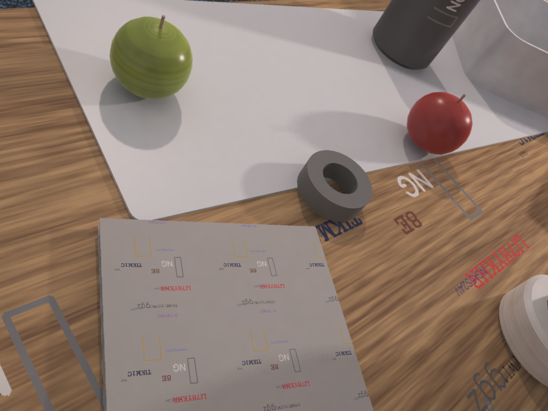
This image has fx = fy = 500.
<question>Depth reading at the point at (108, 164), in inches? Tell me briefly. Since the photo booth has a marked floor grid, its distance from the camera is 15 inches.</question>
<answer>The distance between the lens and the point at (108, 164) is 15 inches.</answer>
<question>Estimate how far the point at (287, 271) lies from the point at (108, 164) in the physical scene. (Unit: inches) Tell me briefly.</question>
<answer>Going straight from the point at (108, 164) to the point at (287, 271) covers 6.3 inches.</answer>
